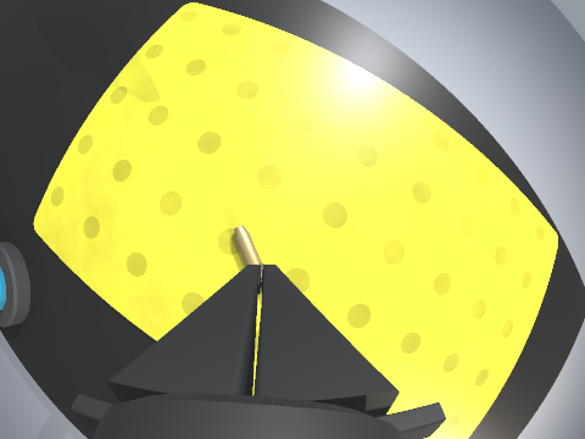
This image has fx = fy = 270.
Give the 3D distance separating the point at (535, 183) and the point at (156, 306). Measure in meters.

1.701

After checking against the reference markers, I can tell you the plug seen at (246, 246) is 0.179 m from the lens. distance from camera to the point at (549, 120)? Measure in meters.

1.127

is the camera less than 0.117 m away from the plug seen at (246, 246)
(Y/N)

N

